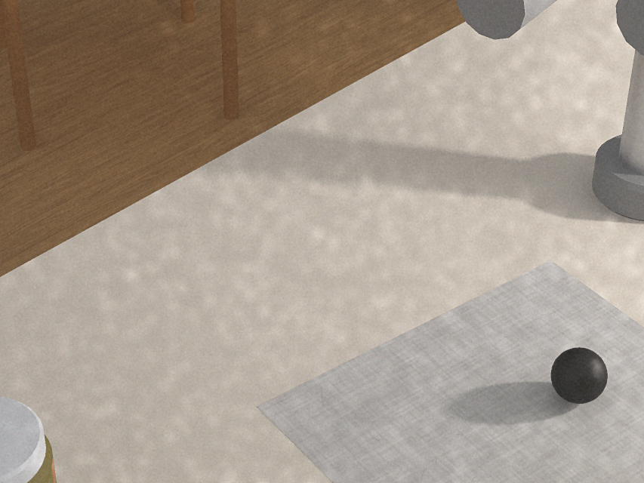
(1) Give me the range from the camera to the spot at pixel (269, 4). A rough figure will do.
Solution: roughly 315 centimeters
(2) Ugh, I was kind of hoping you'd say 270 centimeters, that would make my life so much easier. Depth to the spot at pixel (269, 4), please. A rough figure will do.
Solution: roughly 315 centimeters
